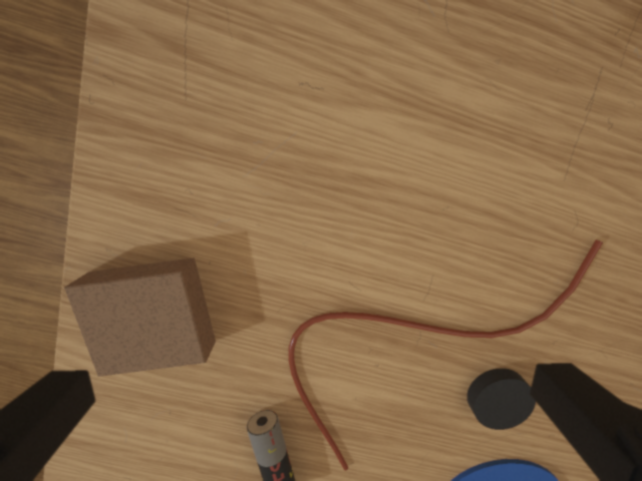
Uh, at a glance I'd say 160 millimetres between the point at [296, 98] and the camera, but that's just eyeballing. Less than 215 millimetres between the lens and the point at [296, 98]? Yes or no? Yes.
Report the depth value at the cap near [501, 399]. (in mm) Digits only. 228
